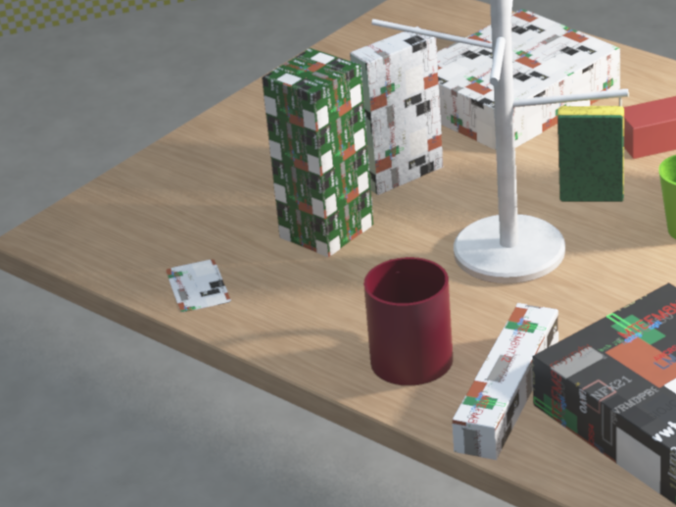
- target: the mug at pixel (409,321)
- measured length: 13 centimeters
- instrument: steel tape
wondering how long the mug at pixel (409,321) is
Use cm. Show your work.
Physical size: about 13.0 cm (given)
There's nothing to calculate: the length is 13.0 cm.
